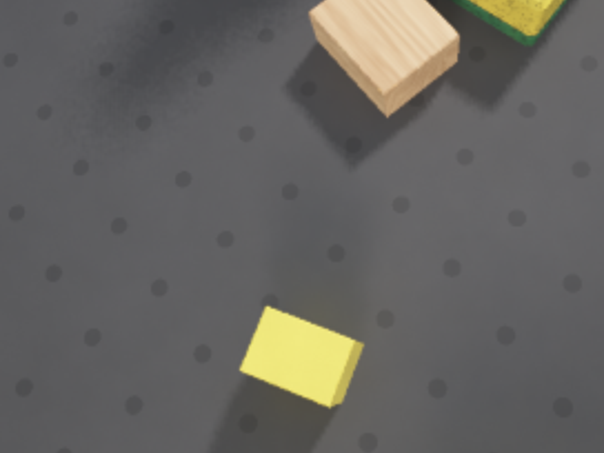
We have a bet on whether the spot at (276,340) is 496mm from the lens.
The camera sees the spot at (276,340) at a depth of 184mm.
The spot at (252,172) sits 228mm from the camera.
